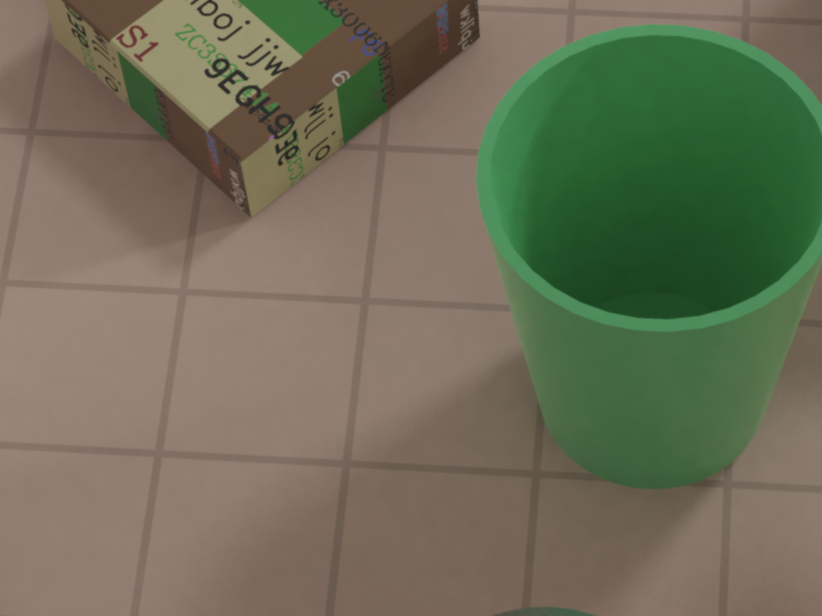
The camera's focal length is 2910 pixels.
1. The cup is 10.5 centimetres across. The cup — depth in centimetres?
96.7 centimetres.
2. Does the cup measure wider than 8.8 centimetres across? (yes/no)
Yes.
